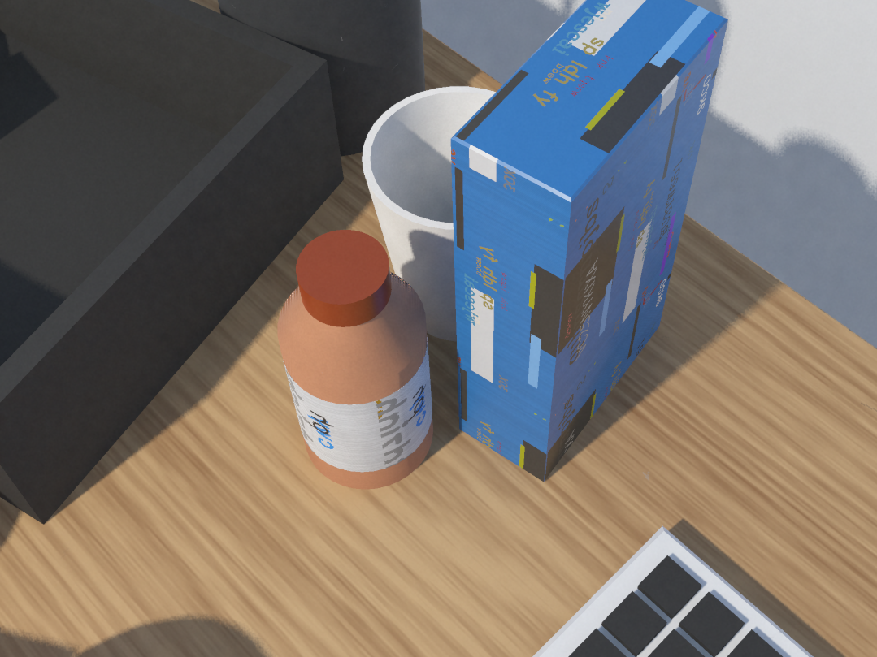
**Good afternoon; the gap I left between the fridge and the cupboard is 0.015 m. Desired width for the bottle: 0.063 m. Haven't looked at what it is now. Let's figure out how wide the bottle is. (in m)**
approx. 0.049 m

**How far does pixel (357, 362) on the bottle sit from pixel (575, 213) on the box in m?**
approx. 0.103 m

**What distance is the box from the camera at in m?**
approx. 0.326 m

